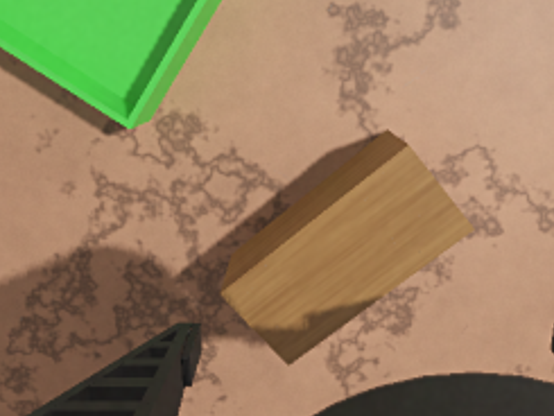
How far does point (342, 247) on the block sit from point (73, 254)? around 124 mm
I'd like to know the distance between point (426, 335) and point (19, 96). around 207 mm
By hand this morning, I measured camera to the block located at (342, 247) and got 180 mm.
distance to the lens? 180 mm
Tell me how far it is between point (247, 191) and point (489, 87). around 107 mm
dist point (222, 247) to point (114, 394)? around 120 mm
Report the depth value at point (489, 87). around 201 mm
